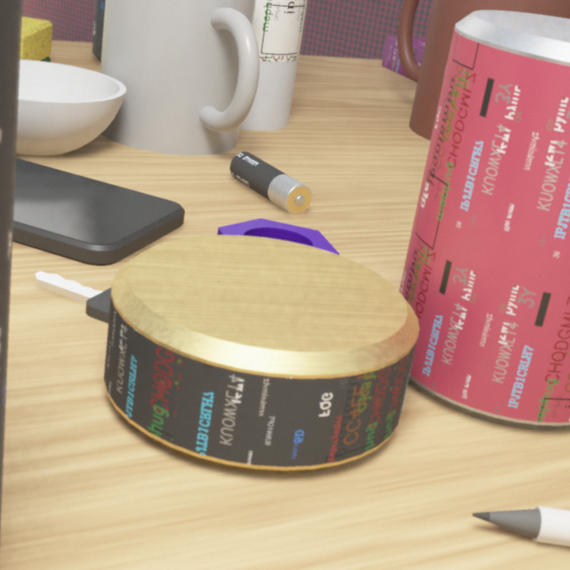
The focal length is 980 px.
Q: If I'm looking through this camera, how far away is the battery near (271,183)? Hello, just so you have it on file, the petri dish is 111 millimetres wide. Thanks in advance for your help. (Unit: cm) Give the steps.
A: True span ~ 1.4 cm
Opposite edges: (262, 196), (278, 170)
Span in the image = sqrt((278 - 262)**2 + (196 - 170)**2) = 31 px
Depth = focal length * true span / span in the image = 980 * 1.4 / 31 = 44.3 cm
